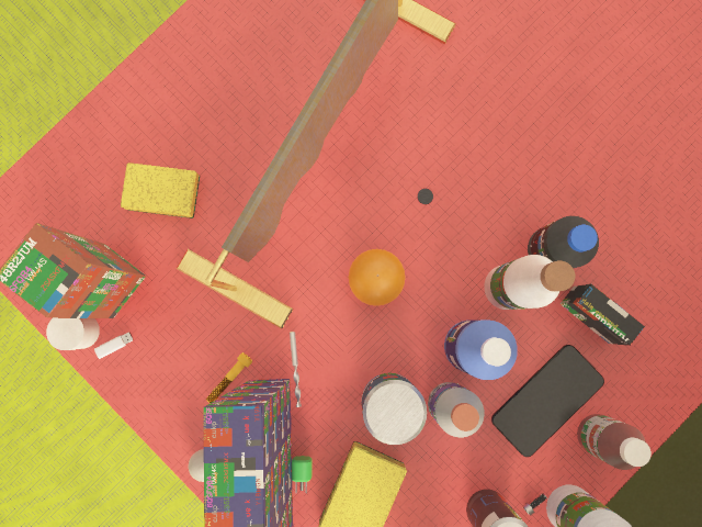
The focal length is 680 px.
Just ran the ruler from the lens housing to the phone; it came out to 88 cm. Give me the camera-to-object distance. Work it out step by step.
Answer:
Distance = 88.0 cm (given)
No estimate is needed, so the answer is 88.0 cm.
